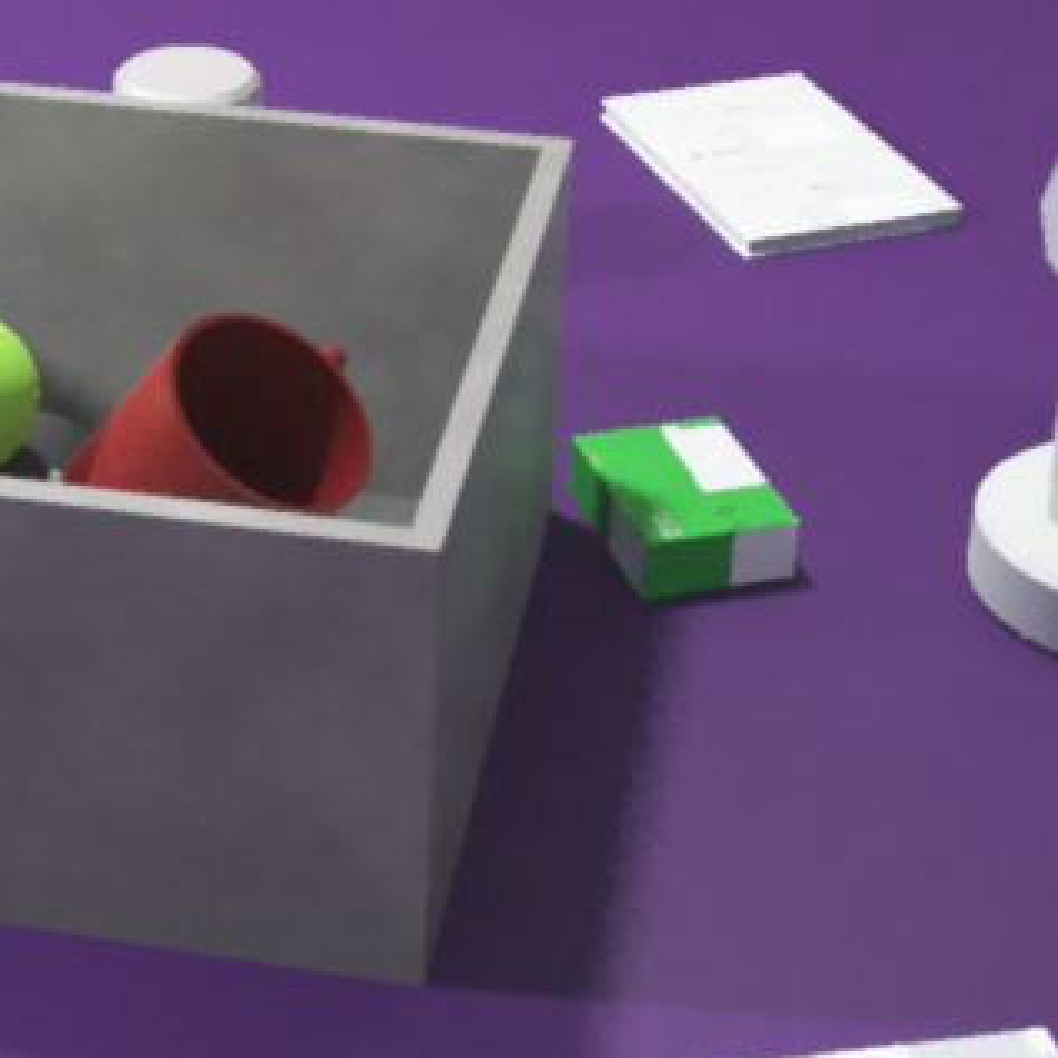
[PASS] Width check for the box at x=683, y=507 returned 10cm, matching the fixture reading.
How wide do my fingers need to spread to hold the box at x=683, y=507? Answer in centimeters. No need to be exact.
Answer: No need to estimate: it's 10cm.
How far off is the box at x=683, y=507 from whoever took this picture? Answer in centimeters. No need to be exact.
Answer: 153cm.
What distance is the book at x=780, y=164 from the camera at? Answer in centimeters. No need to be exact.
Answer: The depth is 197cm.
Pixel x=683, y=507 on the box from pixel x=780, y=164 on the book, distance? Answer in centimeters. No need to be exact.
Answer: Straight line: 50cm.
